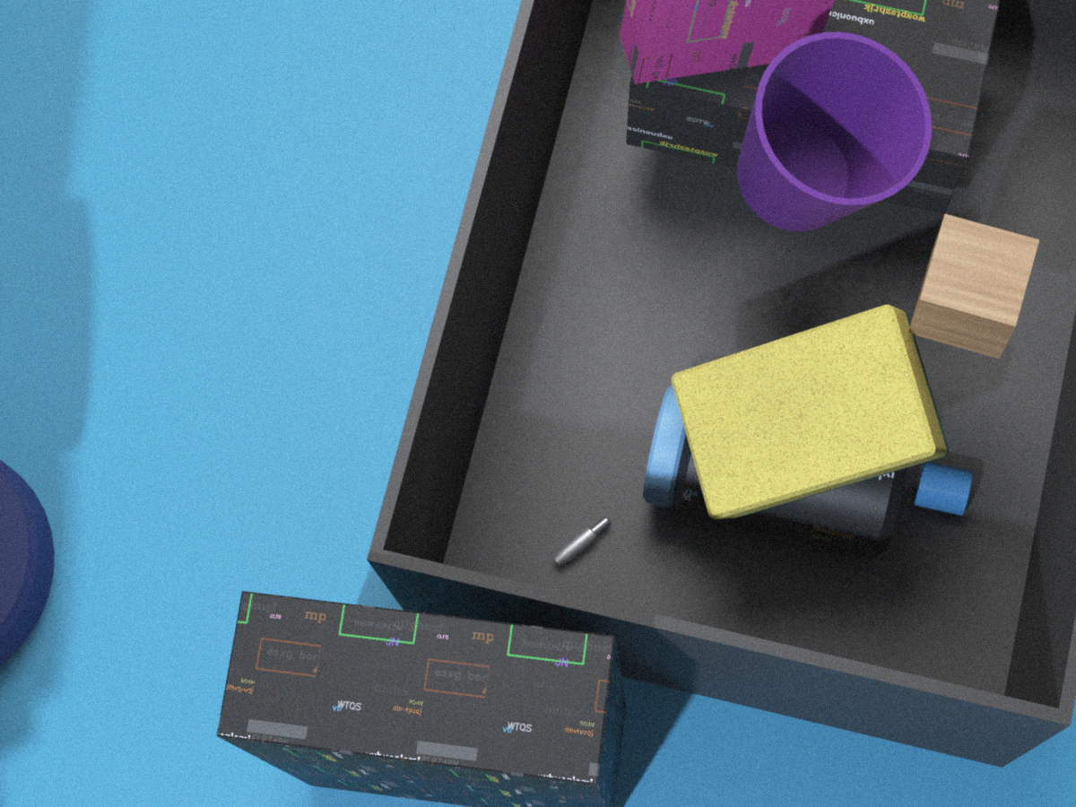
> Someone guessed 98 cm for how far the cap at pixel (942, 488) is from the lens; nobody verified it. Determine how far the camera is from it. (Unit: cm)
About 97 cm.
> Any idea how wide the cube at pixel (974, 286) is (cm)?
About 4 cm.
